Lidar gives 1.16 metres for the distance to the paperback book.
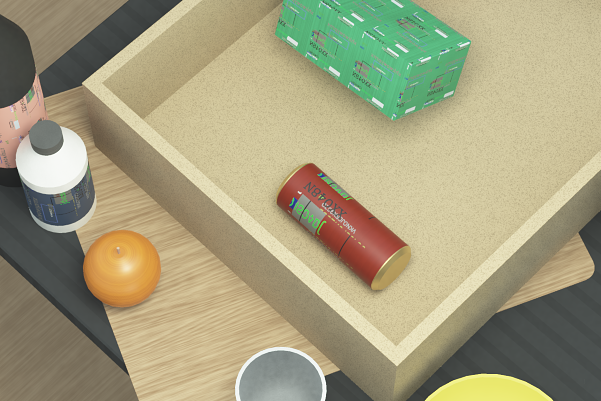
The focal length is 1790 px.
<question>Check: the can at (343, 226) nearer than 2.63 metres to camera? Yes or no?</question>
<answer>yes</answer>
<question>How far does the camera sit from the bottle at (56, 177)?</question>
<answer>1.63 metres</answer>
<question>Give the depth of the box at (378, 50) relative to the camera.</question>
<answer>1.65 metres</answer>
